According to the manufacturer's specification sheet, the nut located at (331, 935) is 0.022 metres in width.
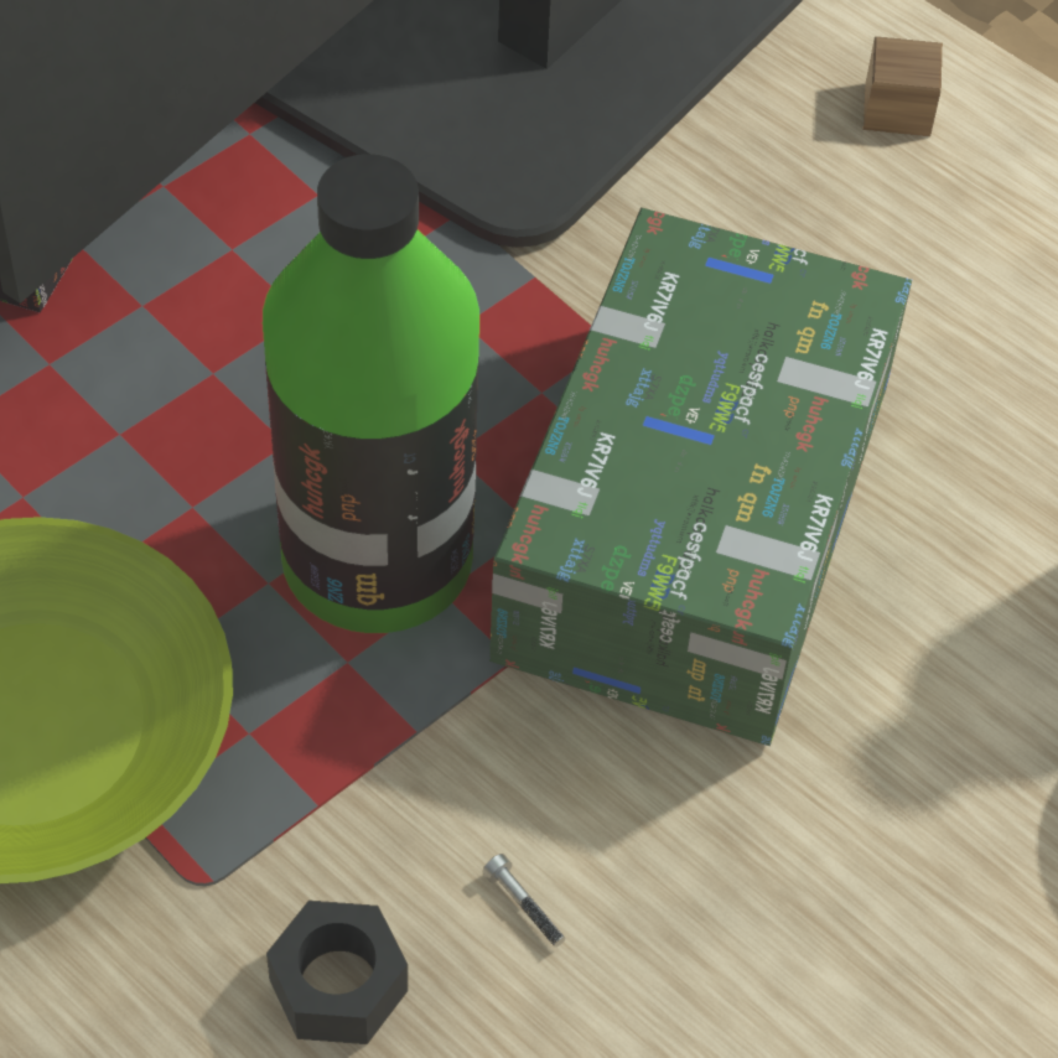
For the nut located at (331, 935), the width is 0.022 metres.
